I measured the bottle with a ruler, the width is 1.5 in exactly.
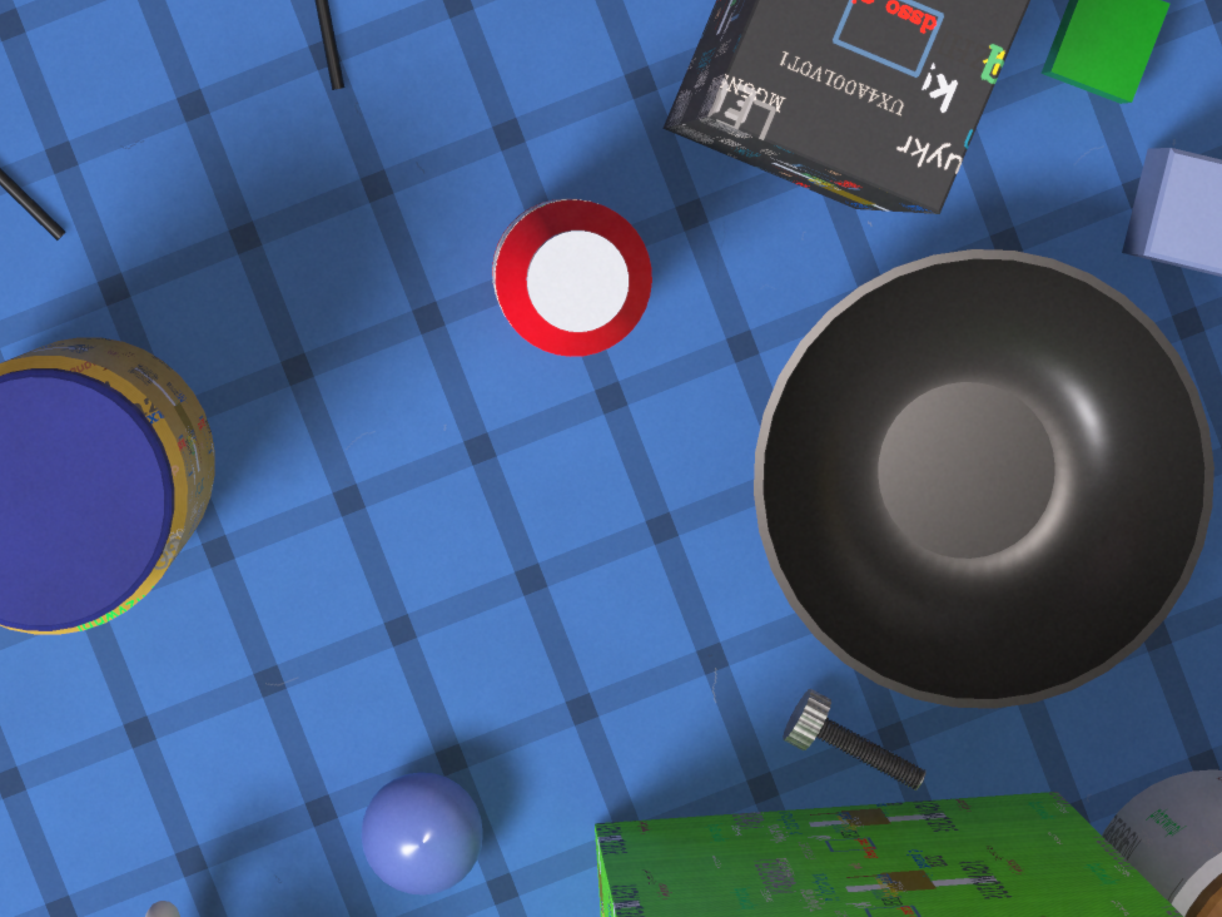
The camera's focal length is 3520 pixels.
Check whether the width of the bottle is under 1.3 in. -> No.
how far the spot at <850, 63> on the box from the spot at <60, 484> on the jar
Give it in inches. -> 7.9
